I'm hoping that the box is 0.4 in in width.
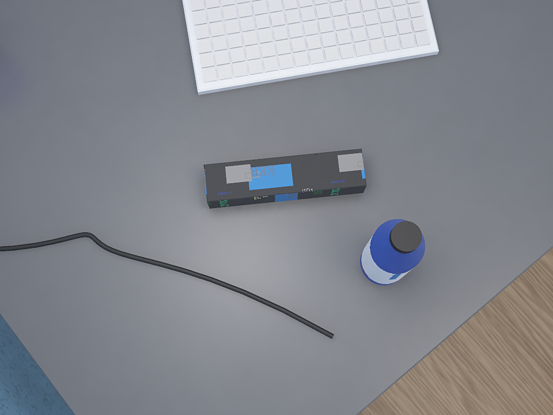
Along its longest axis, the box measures 7.2 in.
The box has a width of 2 in.
